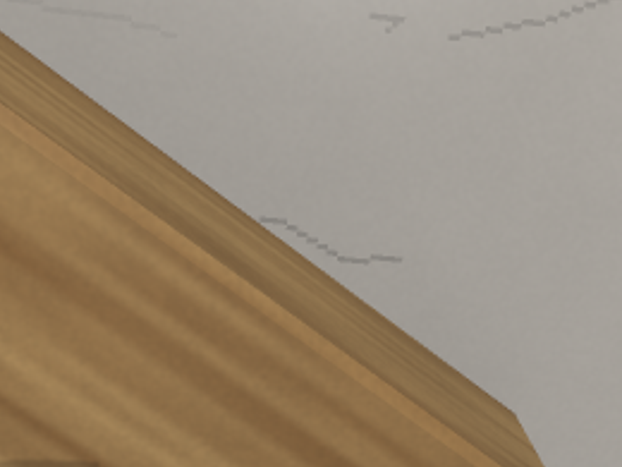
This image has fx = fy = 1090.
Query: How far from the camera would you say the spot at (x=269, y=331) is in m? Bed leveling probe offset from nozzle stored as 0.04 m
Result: 0.1
